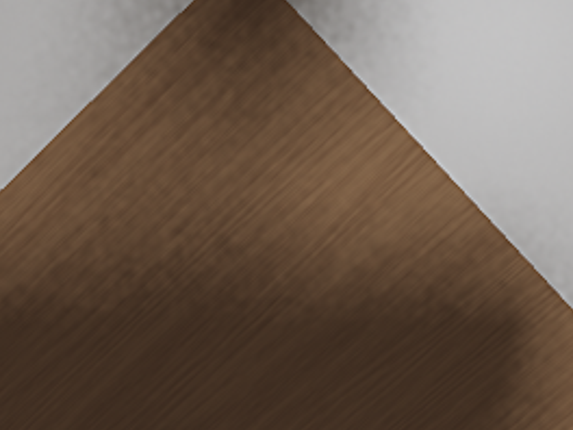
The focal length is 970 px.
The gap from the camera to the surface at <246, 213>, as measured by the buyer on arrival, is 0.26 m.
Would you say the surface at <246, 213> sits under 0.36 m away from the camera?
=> Yes.
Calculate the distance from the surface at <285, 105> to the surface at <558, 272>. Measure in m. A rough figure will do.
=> 0.08
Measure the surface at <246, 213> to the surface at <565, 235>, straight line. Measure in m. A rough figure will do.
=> 0.08
